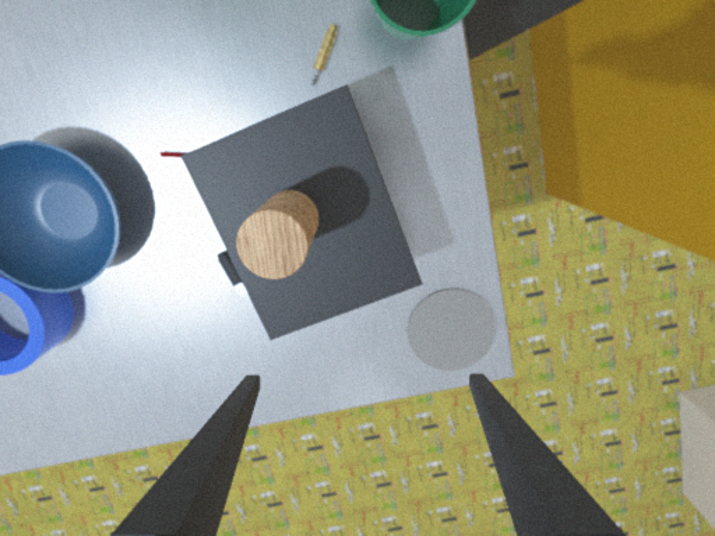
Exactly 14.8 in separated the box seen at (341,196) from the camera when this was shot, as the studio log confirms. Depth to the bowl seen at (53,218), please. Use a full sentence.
Seen from the camera, the bowl seen at (53,218) lies at a depth of 18.2 in.
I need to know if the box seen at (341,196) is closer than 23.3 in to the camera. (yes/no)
yes
